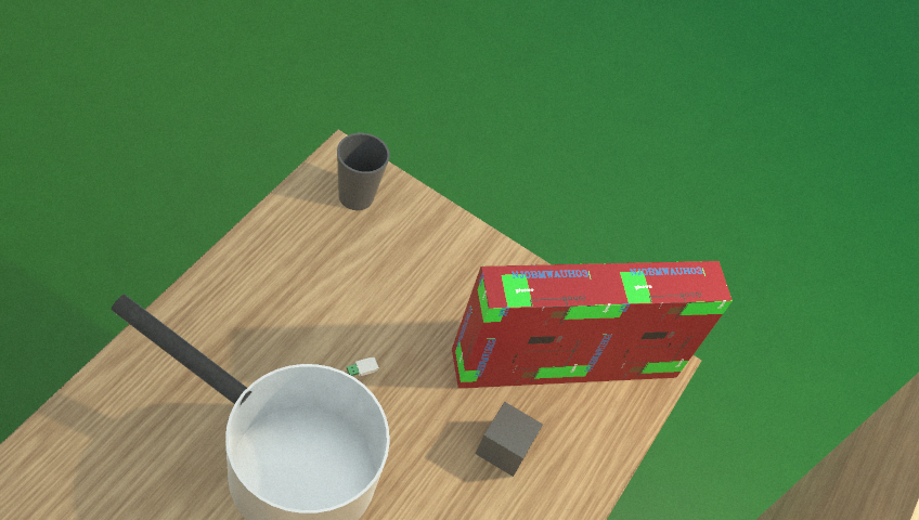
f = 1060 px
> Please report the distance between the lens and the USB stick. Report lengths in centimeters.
Around 126.5cm
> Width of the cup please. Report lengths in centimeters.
Around 5.8cm
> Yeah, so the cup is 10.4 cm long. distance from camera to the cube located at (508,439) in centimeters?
Around 124.4cm
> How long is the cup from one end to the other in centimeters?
10.4cm
